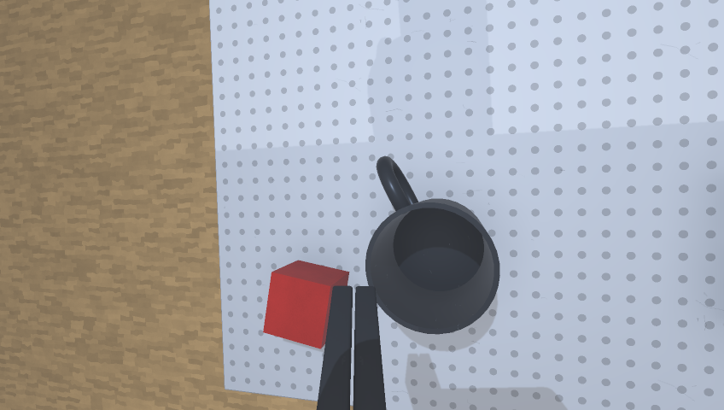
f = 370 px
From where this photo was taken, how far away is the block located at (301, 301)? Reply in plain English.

26.2 cm or so.

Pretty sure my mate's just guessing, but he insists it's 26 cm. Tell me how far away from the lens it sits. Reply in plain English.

26.2 cm from the camera.

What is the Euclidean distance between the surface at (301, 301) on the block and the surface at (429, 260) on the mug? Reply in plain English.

Estimated: 10 cm.

